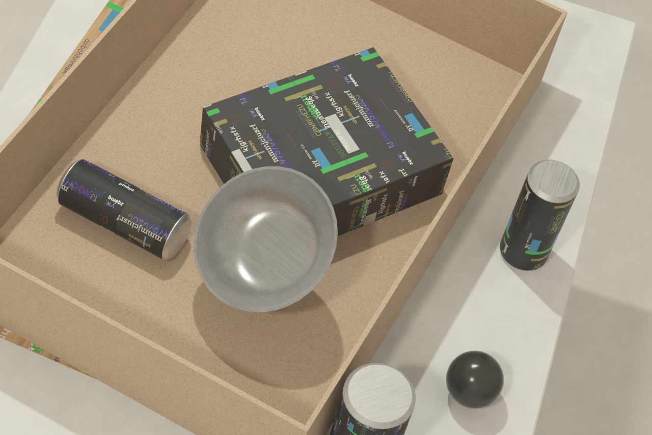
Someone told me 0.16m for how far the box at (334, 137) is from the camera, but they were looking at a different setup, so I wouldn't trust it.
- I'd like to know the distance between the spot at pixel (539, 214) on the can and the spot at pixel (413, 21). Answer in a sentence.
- As the crow flies, the spot at pixel (539, 214) on the can to the spot at pixel (413, 21) is 0.37m.
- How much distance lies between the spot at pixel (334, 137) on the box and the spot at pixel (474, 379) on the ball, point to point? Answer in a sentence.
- The Euclidean distance from the spot at pixel (334, 137) on the box to the spot at pixel (474, 379) on the ball measures 0.3m.
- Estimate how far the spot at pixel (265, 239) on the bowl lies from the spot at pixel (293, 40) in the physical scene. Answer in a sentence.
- Measured in 3D, the distance from the spot at pixel (265, 239) on the bowl to the spot at pixel (293, 40) is 0.33m.
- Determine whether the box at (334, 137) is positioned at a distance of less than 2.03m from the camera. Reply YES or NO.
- YES.
